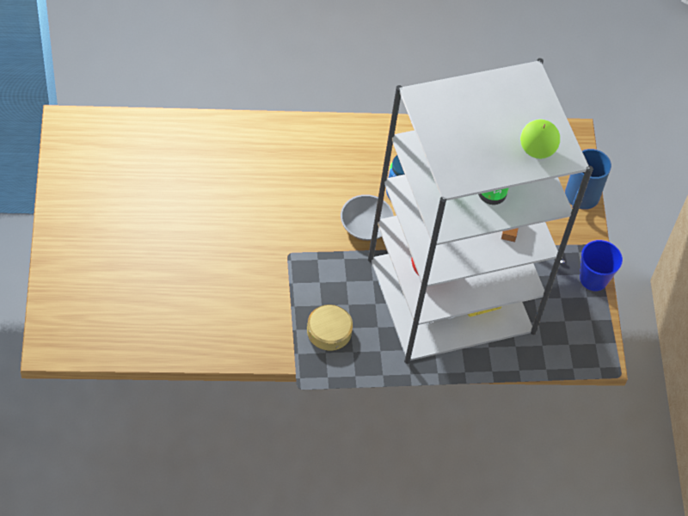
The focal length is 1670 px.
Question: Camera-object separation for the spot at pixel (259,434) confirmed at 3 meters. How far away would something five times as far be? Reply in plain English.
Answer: Going by the figure you gave, it's 15 meters.

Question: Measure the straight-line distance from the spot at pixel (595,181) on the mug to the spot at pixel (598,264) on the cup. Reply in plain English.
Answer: The spot at pixel (595,181) on the mug and the spot at pixel (598,264) on the cup are 0.13 meters apart.

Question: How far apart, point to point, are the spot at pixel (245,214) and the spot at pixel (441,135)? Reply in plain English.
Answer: A straight line from the spot at pixel (245,214) to the spot at pixel (441,135) would be 0.52 meters long.

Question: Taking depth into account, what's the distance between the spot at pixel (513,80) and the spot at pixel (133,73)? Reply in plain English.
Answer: The Euclidean distance from the spot at pixel (513,80) to the spot at pixel (133,73) measures 1.34 meters.

